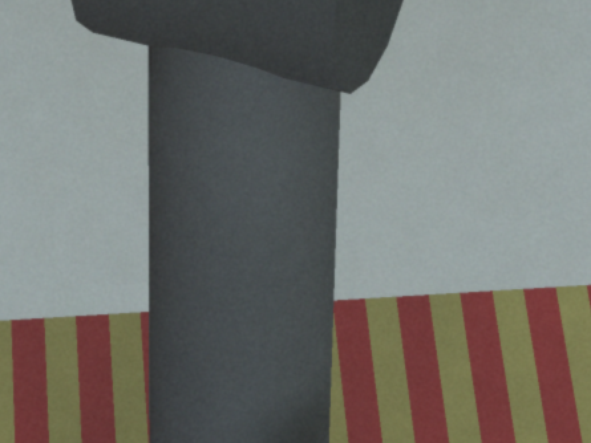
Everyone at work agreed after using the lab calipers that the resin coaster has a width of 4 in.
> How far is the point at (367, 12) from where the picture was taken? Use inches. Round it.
43 in
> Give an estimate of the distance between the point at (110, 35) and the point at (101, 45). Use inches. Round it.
63 in
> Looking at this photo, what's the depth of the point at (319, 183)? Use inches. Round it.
44 in
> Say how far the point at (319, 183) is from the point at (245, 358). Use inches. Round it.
2 in
